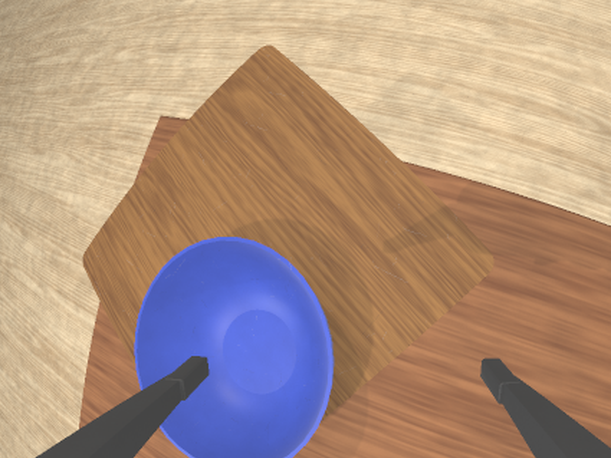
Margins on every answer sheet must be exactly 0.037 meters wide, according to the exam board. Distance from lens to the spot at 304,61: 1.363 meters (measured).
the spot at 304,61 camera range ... 1.363 meters
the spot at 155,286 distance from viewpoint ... 0.379 meters
